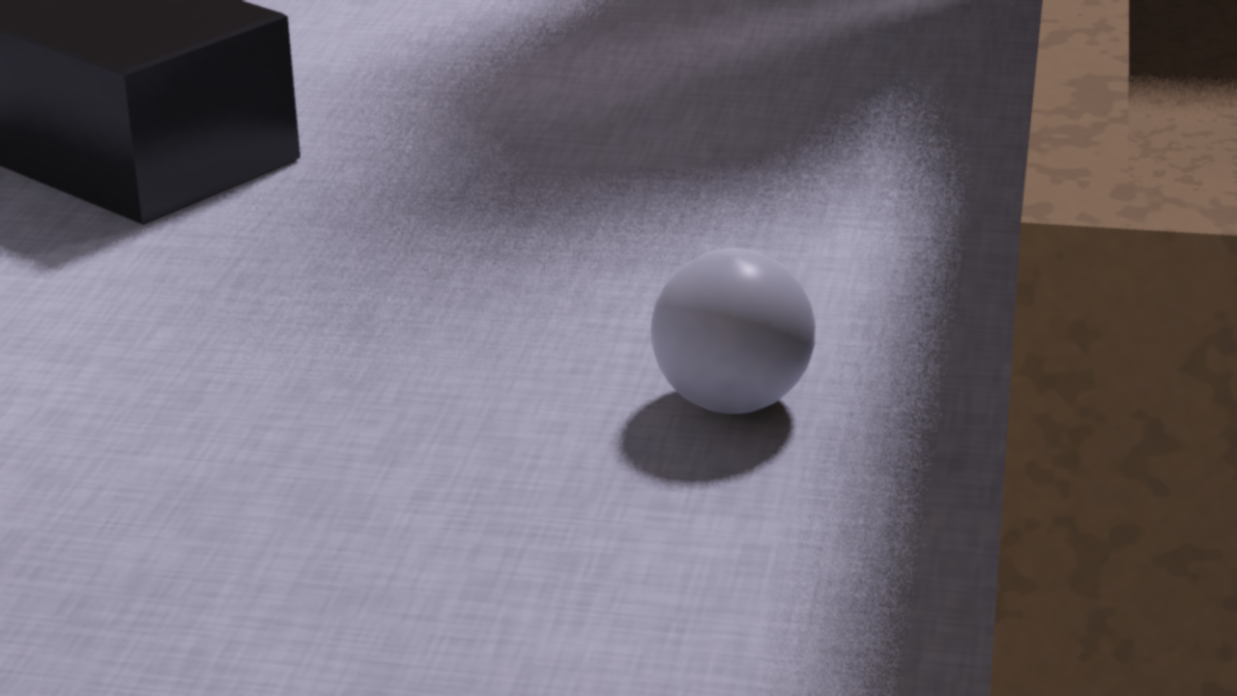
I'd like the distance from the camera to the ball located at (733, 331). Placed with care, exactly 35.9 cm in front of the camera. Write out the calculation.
Depth = 35.9 cm (given)
There's nothing to calculate: the depth is 35.9 cm.
